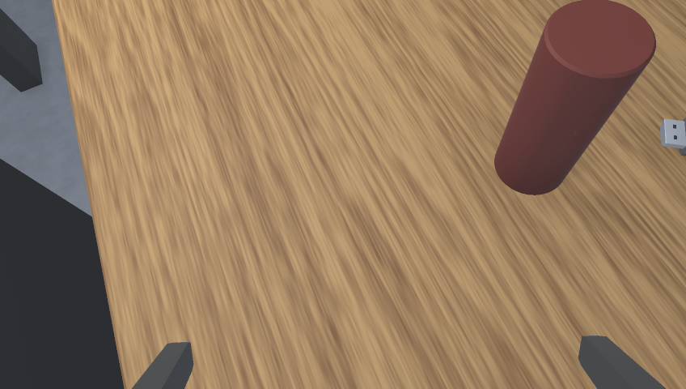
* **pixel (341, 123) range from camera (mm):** 246
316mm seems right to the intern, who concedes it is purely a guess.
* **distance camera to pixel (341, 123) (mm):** 246
